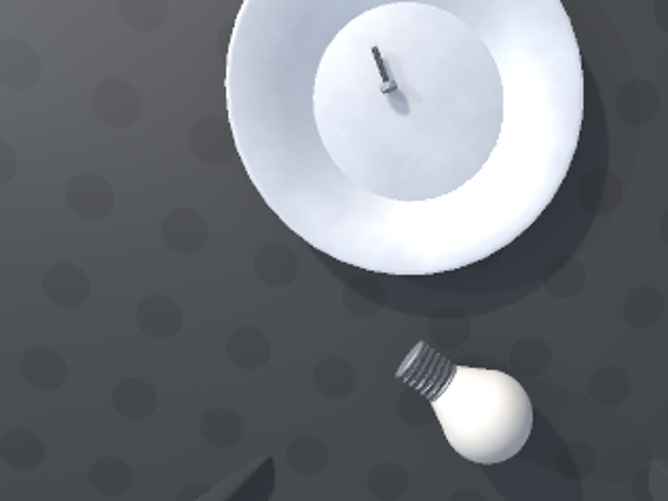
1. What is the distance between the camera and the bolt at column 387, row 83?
278 mm
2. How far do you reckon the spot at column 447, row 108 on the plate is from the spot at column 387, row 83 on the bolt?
36 mm
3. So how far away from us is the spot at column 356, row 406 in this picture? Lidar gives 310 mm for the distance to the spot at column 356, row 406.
310 mm
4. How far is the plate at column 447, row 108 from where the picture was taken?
277 mm
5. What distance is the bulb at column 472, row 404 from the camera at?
247 mm
